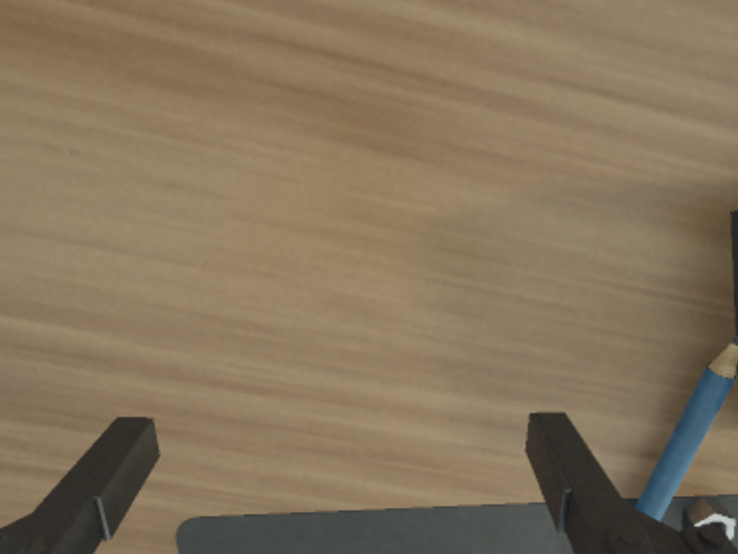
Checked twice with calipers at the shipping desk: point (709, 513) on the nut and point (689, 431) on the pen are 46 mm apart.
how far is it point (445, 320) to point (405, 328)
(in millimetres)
roughly 15 mm
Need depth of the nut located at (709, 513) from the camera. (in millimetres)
roughly 213 mm
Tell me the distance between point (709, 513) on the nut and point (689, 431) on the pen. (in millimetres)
46 mm
